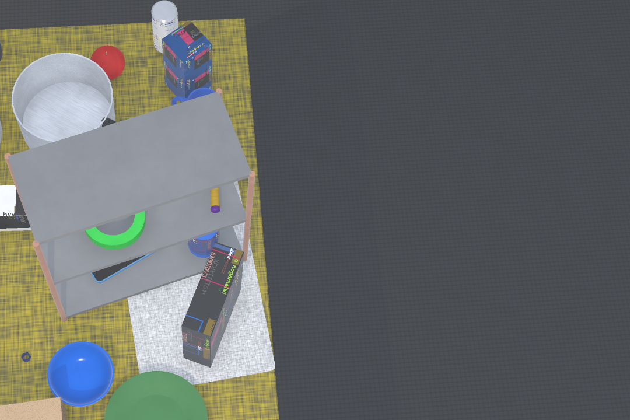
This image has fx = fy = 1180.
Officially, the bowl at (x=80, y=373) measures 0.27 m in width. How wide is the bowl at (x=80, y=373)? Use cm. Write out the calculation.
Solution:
Physical span = 27.0 cm (your figure)
So the width is 27.0 cm.
